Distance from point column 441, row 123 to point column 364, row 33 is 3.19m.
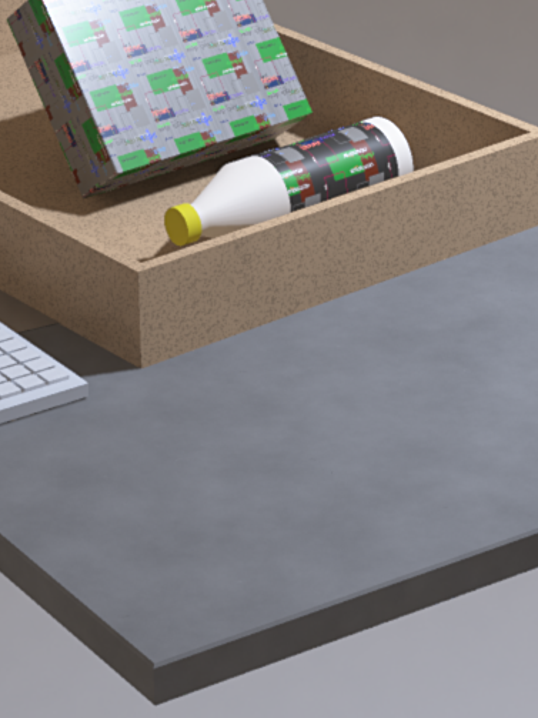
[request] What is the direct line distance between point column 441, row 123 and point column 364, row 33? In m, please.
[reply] I get 3.19m.
